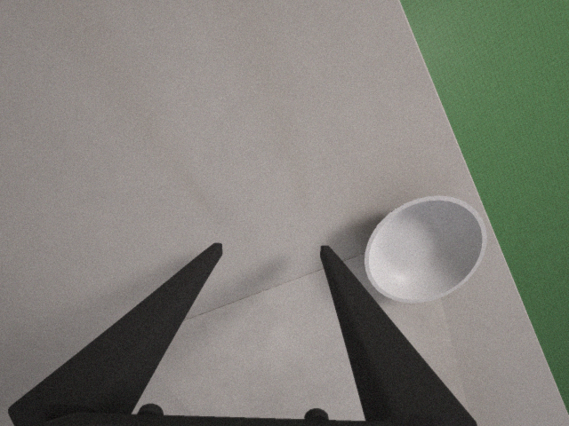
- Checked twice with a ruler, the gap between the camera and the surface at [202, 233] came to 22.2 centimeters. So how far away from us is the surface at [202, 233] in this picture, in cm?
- 22.2 centimeters.
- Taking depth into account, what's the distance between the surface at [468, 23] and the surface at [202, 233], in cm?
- 142.4 centimeters.
